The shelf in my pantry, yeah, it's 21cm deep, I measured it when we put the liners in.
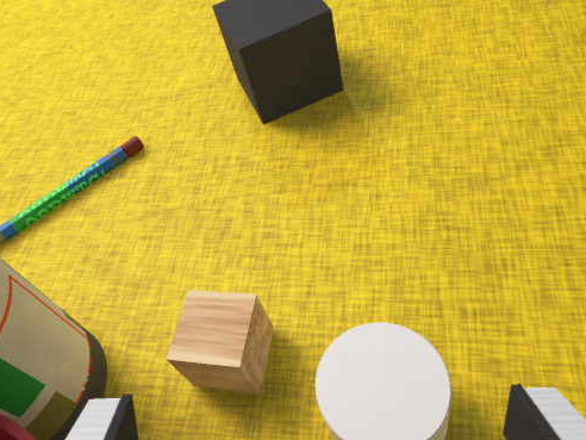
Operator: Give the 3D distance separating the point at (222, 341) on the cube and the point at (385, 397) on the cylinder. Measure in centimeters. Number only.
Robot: 6.4
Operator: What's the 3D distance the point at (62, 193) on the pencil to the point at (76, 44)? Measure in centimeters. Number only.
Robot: 18.5
